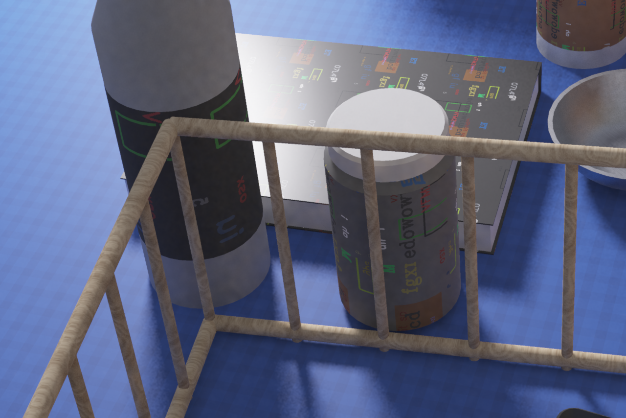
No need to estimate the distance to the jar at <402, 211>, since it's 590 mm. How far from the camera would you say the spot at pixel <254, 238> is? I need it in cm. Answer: 65.3 centimeters
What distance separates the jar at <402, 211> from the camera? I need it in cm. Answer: 59 centimeters
